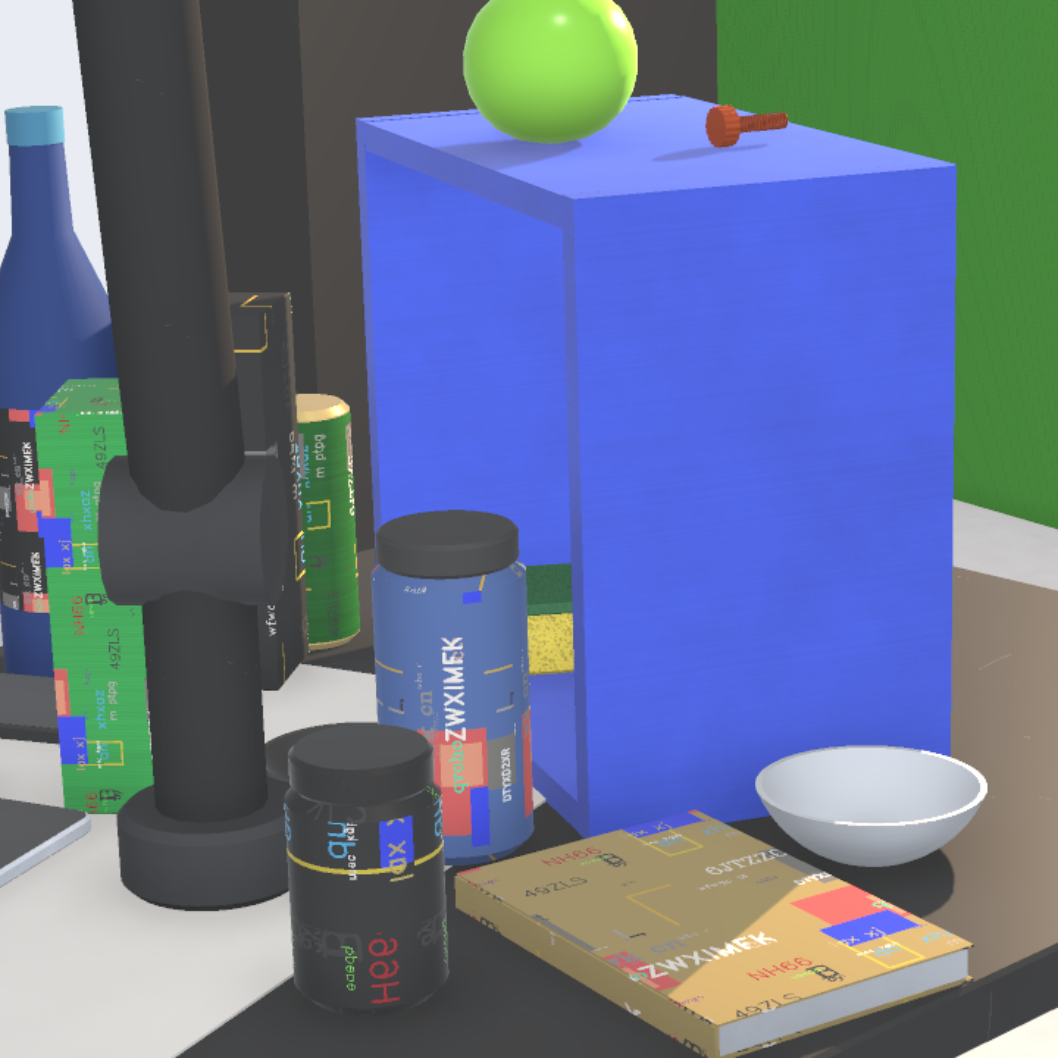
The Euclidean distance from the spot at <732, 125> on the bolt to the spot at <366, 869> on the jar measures 43.2 centimetres.
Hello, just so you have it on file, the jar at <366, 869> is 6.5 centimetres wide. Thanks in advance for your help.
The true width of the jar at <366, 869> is 6.5 centimetres.
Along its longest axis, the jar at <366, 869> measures 12.2 centimetres.
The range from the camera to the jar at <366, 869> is 118 centimetres.
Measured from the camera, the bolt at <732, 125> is 144.5 centimetres away.
